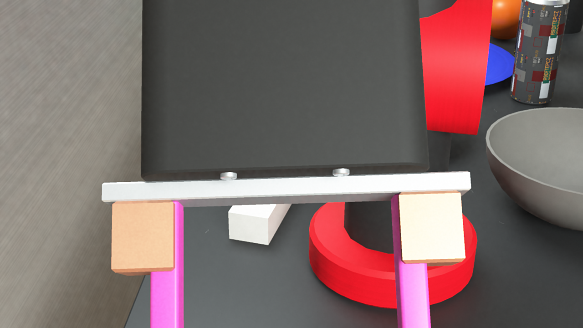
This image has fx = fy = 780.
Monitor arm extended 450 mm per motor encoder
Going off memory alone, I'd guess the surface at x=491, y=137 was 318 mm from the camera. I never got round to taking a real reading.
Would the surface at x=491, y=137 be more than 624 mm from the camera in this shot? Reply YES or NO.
YES.
